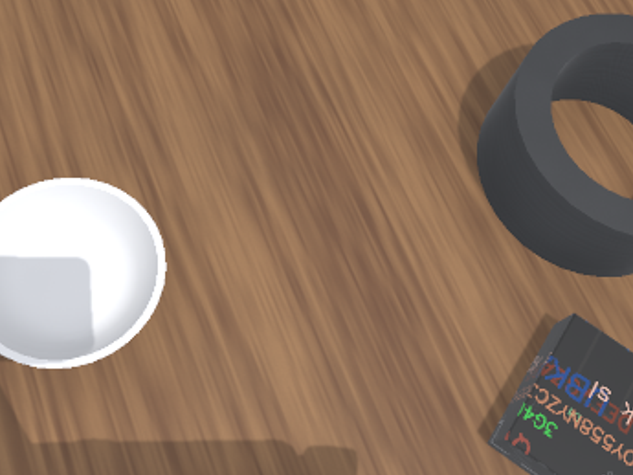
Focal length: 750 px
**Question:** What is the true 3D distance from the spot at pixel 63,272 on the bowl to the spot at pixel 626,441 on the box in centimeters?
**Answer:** 23cm

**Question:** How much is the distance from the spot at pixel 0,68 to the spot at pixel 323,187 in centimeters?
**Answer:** 16cm

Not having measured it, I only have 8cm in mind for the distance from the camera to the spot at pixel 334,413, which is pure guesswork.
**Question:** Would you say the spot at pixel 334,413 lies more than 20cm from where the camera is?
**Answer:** Yes

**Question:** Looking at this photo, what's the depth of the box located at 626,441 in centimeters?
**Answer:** 29cm

